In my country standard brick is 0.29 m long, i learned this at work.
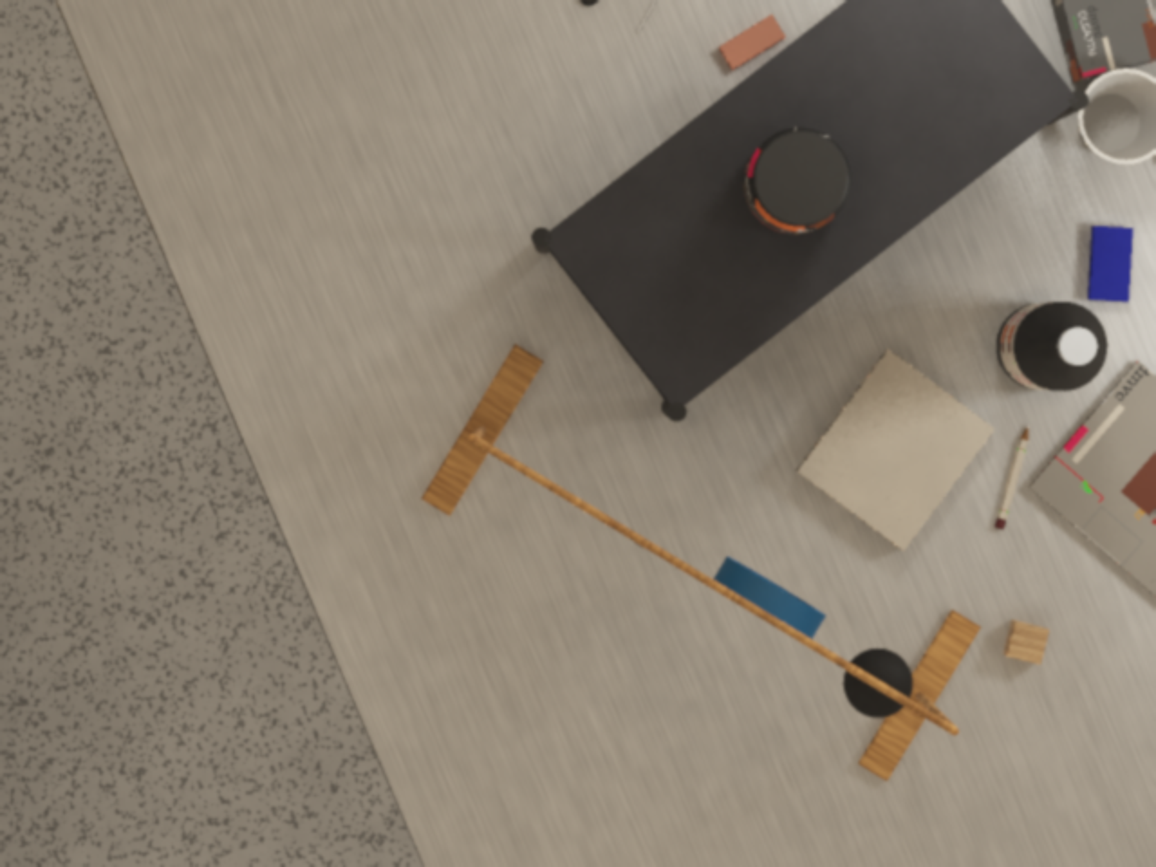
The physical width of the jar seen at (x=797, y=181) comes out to 0.08 m.
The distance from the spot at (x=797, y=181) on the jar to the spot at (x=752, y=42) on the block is 0.37 m.
